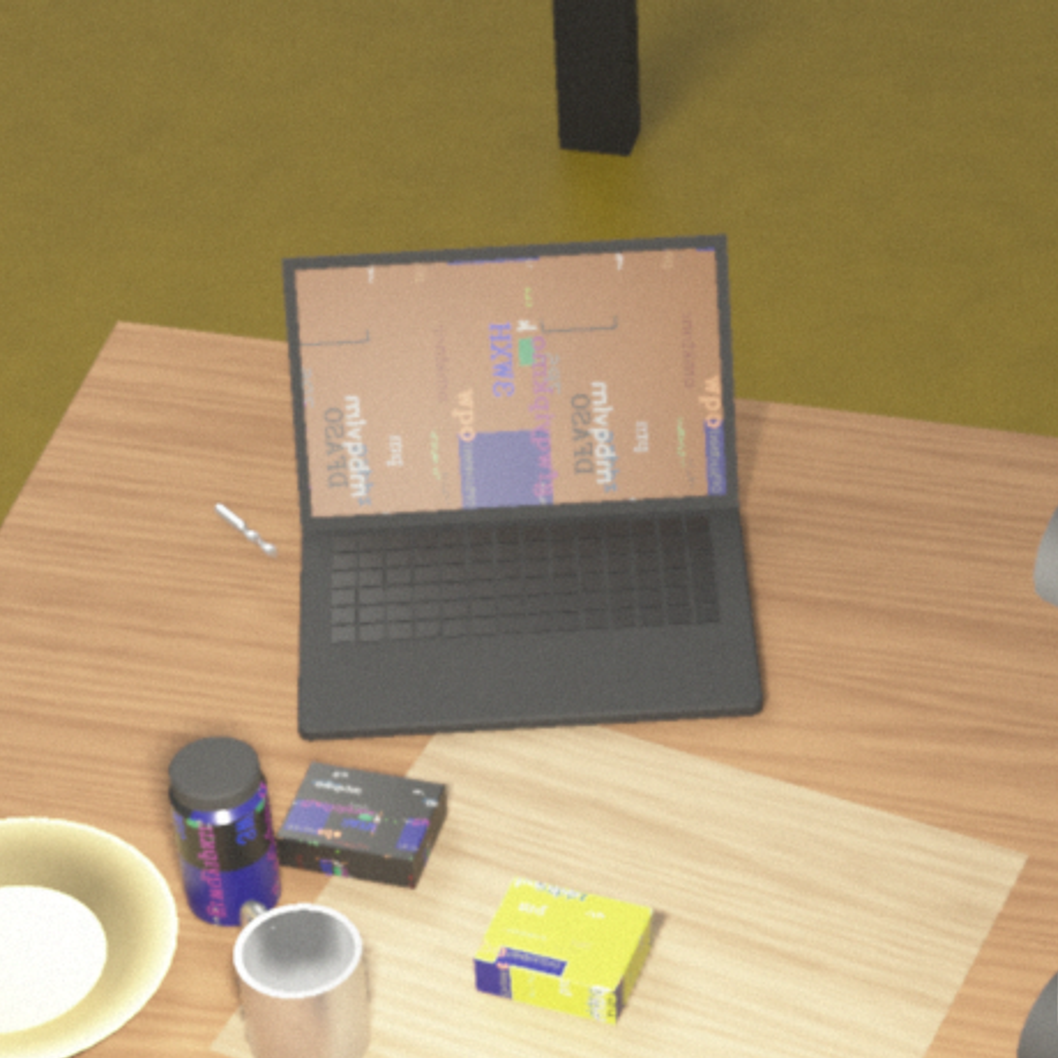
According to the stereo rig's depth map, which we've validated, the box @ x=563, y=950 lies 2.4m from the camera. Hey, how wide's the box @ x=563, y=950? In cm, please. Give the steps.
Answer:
Depth = 240.0 cm, as given
Edge pixels: (486, 931), (639, 968)
Apparent size = √((639 - 486)² + (968 - 931)²) = 157 px
Focal length ≈ 3300 px
Actual size = depth · apparent size / focal length = 240.0 · 157 / 3300 = 11.4 cm
